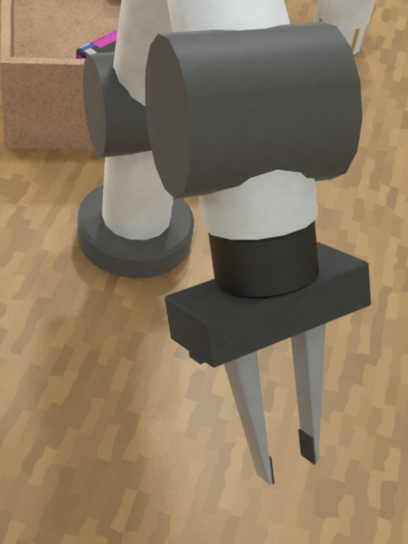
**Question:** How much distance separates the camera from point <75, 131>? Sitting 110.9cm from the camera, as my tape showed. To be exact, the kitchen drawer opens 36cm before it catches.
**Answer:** 110.9cm

